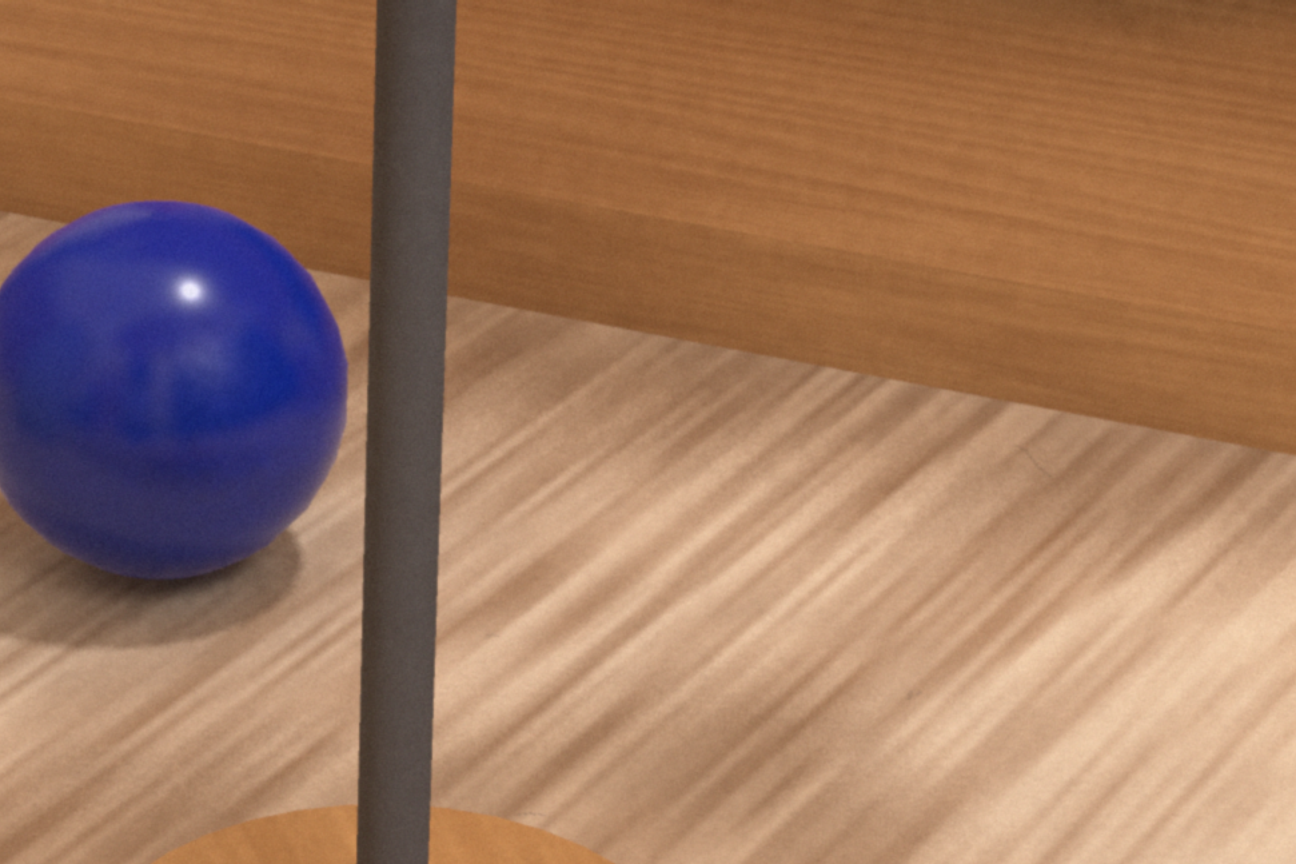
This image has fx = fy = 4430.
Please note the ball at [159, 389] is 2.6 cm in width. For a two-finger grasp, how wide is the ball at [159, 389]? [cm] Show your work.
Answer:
Actual size = 2.6 cm (as stated)
There's nothing to calculate: the width is 2.6 cm.
